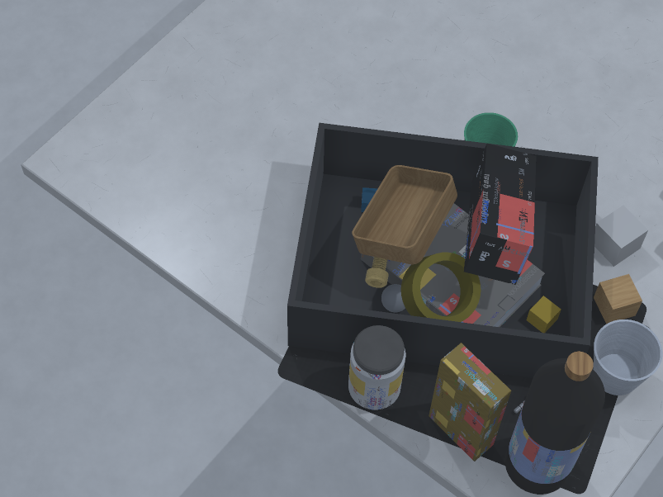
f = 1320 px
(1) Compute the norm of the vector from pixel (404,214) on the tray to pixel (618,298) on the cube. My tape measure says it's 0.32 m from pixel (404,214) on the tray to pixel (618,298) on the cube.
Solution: 0.32 m
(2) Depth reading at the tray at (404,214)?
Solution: approximately 1.86 m
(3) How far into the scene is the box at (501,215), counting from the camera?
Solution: approximately 1.77 m
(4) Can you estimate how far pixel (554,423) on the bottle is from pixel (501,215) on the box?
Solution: approximately 0.33 m
